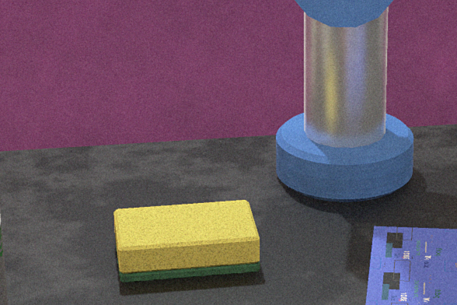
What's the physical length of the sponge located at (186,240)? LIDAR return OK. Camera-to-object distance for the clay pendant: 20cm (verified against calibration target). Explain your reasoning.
Depth: about 105.1 cm
Edges: (116, 246), (258, 235)
Size in the image = sqrt((258 - 116)^2 + (246 - 235)^2) = 142 px
Focal length: about 1620 px
Physical size = depth * size in the image / focal length = 105.1 * 142 / 1620 = 9.2 cm
